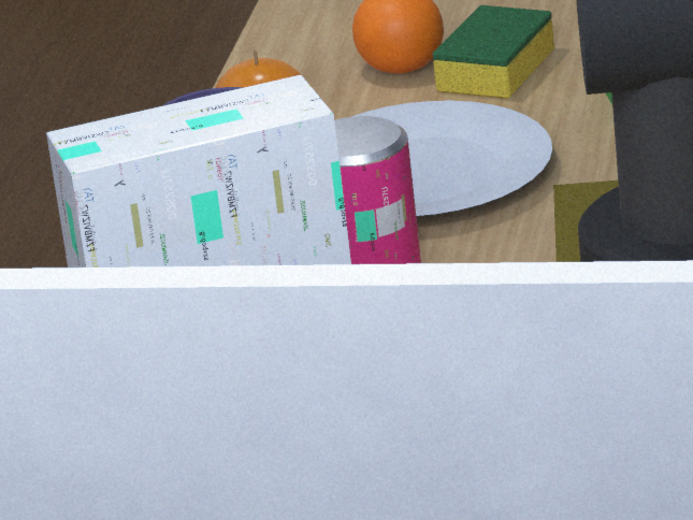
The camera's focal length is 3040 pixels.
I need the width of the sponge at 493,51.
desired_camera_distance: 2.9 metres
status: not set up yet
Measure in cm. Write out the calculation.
Depth ≈ 224.4 cm
Edge pixels: (439, 46), (546, 56)
Size in the image = √((546 - 439)² + (56 - 46)²) = 107 px
Real size = depth × size in the image / focal length = 224.4 × 107 / 3040 = 7.9 cm
